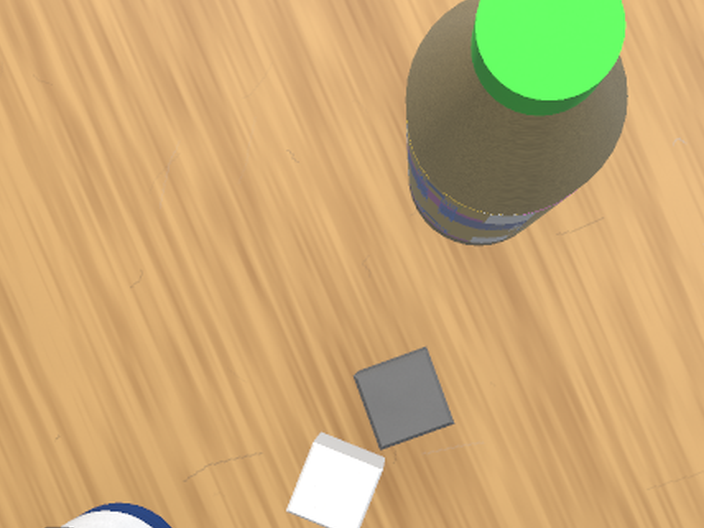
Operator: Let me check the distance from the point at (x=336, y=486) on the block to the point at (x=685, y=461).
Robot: 14.5 cm
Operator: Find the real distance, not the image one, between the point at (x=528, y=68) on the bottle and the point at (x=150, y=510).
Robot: 26.1 cm
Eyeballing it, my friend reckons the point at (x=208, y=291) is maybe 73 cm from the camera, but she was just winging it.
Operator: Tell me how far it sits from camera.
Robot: 35.3 cm
